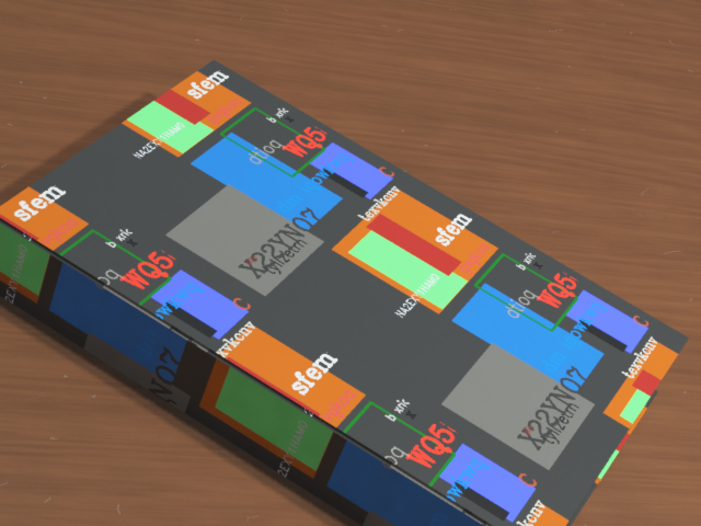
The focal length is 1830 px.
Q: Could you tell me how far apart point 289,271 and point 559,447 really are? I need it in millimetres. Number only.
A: 103
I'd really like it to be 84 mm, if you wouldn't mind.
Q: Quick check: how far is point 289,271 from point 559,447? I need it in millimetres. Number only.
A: 103
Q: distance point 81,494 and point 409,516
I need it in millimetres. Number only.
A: 96
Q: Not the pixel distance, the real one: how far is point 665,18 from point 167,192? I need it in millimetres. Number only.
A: 356
